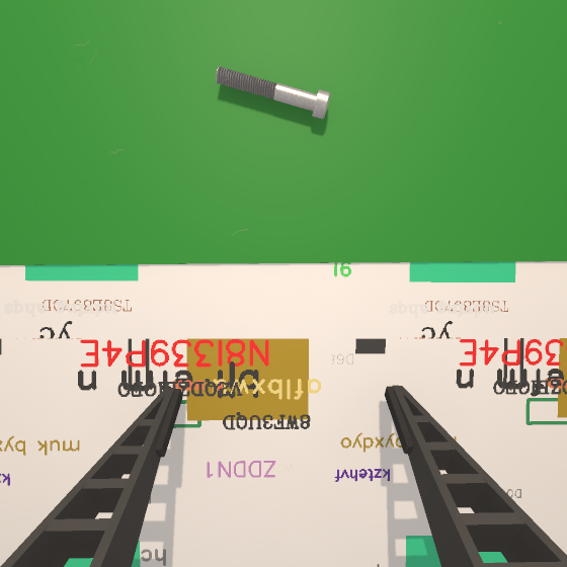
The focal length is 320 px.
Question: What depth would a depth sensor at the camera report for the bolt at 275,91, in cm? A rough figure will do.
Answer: The camera sees the bolt at 275,91 at a depth of 12cm.

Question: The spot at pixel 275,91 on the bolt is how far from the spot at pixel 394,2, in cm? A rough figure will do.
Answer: As the crow flies, the spot at pixel 275,91 on the bolt to the spot at pixel 394,2 is 6cm.

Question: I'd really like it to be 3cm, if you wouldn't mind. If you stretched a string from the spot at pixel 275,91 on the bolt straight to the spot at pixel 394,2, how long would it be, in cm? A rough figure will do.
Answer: Between the spot at pixel 275,91 on the bolt and the spot at pixel 394,2, the distance is 6cm.

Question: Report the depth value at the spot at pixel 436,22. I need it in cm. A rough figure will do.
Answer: The z-distance from the camera to the spot at pixel 436,22 is 13cm.

